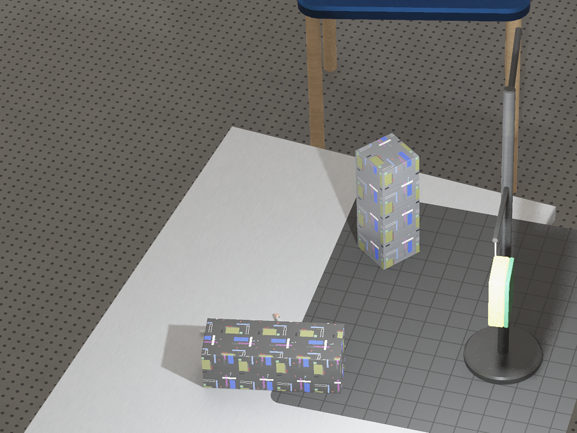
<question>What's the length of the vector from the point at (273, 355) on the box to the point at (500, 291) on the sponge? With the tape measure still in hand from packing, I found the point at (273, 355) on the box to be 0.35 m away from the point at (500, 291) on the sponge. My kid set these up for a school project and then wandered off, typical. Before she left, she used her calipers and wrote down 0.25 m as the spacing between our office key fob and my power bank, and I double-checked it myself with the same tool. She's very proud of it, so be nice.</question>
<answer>0.35 m</answer>
